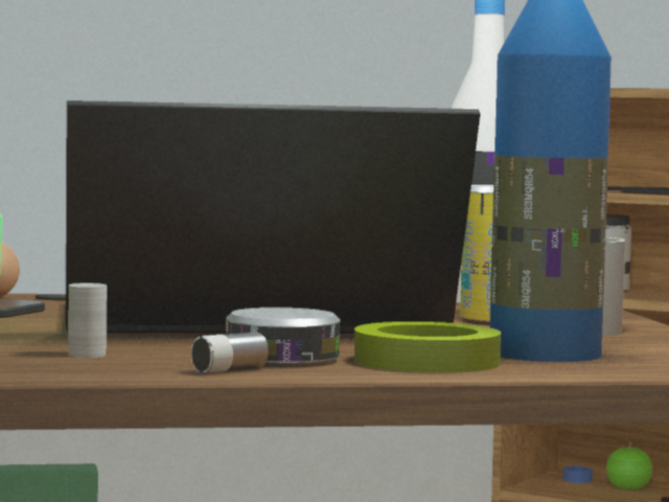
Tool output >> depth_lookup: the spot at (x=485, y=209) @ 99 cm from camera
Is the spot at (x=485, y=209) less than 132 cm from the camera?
yes
